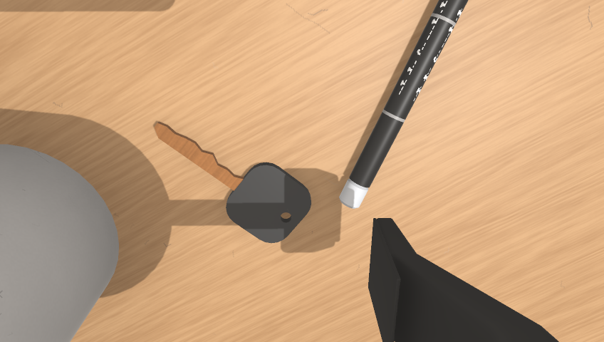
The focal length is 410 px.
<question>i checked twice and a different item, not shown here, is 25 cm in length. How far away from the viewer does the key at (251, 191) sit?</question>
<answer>About 14.4 cm</answer>
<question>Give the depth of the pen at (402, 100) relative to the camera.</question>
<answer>About 13.1 cm</answer>
